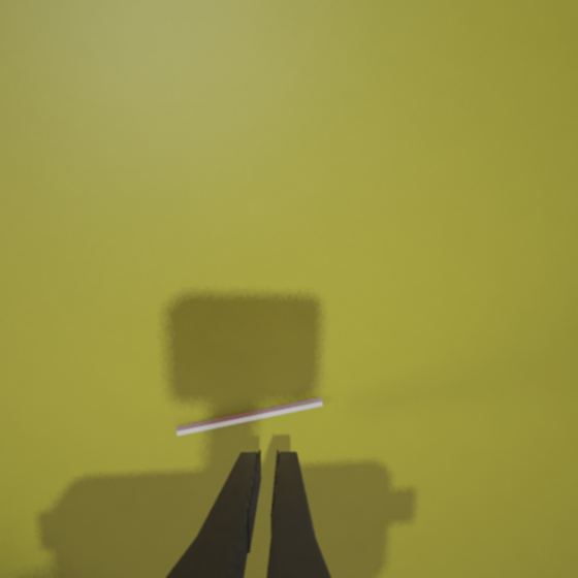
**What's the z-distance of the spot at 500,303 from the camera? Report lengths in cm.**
20.2 cm.

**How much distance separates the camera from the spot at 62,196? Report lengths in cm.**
15.5 cm.

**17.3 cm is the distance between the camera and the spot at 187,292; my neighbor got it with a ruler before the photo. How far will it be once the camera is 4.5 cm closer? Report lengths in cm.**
12.8 cm.

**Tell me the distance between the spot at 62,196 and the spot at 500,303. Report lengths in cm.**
18.1 cm.

